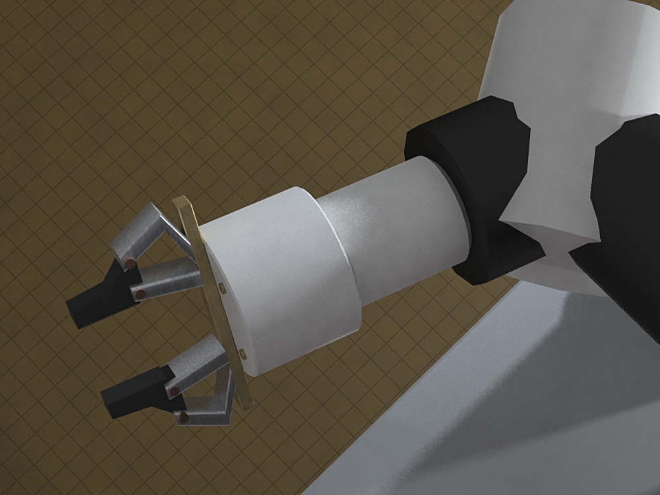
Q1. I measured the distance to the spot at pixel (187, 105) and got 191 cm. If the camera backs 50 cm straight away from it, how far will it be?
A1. 241 cm

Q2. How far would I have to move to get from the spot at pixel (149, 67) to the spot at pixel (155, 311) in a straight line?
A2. 33 cm

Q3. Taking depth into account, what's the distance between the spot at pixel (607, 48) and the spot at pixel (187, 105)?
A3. 131 cm

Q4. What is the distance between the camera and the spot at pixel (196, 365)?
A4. 63 cm

